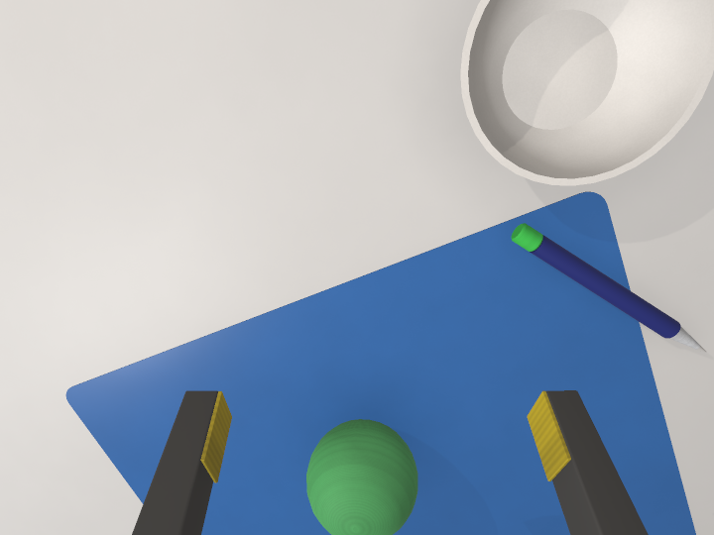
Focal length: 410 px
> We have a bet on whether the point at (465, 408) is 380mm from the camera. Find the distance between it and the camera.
About 254mm from the camera.
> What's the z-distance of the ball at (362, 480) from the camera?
It's roughly 210mm from the lens.
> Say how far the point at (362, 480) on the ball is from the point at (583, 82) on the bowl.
Straight line: 218mm.
